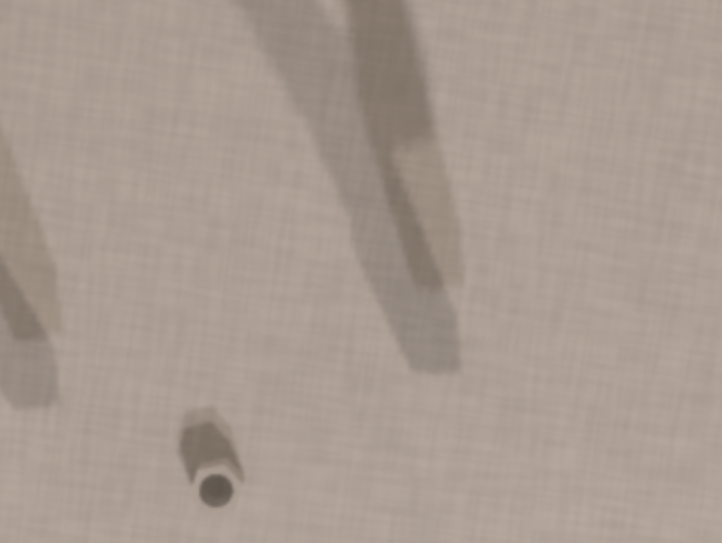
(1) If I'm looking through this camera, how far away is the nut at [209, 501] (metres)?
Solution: 0.126
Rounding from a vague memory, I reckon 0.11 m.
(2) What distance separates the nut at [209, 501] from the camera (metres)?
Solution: 0.126
